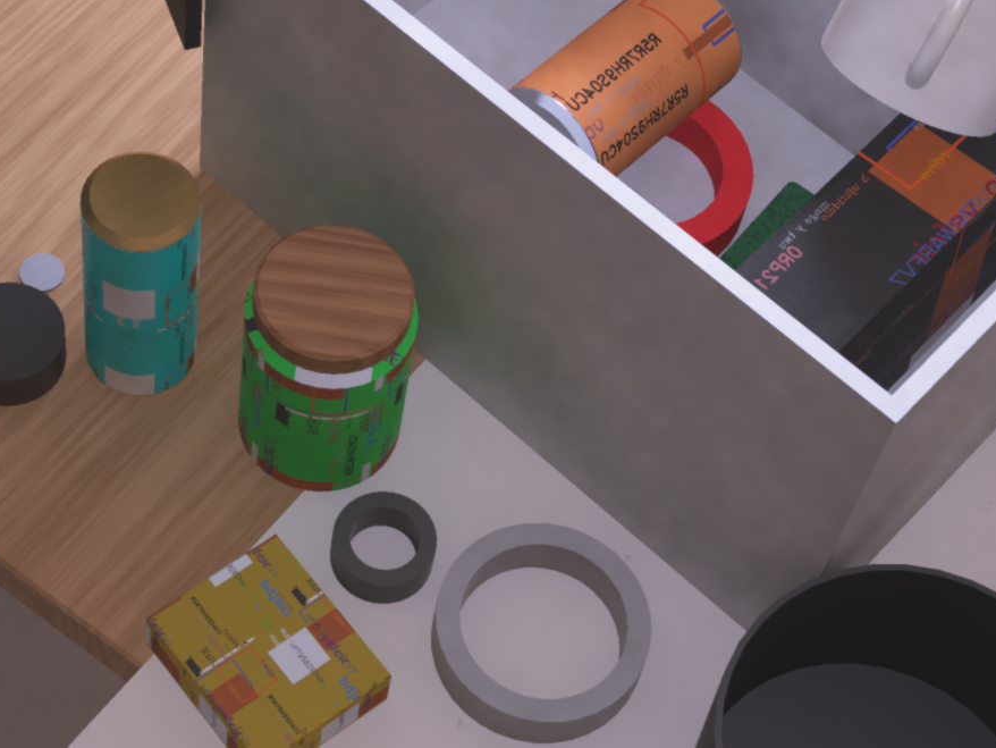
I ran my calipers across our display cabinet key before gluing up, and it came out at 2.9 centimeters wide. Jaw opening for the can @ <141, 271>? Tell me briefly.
About 5.1 centimeters across.
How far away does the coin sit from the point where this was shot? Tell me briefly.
Roughly 124.8 centimeters from the viewpoint.
